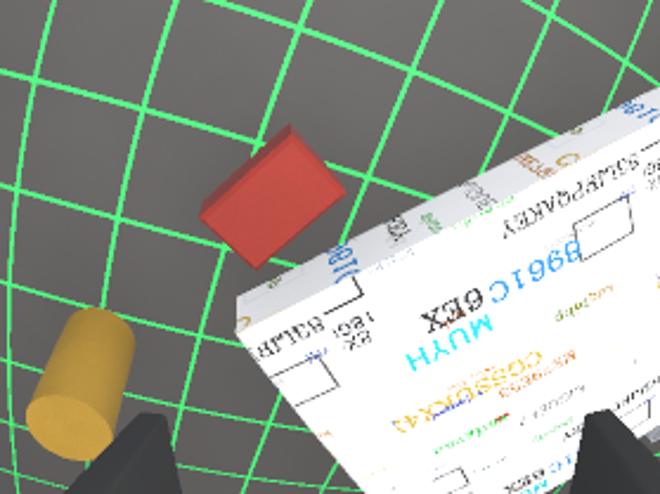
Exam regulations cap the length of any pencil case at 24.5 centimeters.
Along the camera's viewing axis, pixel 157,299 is 17.6 centimeters out.
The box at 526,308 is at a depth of 17.1 centimeters.
